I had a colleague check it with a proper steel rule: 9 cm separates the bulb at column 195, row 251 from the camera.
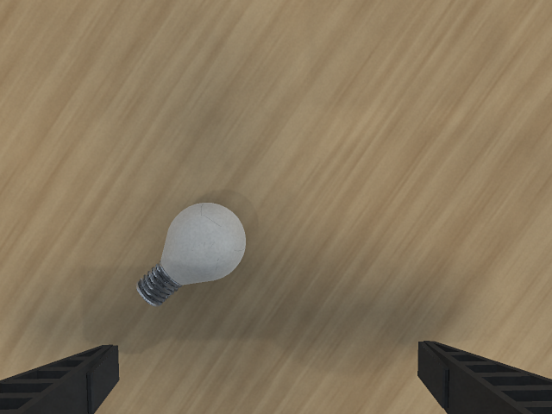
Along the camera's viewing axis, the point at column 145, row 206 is 10.9 cm out.
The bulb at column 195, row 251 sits 9 cm from the camera.
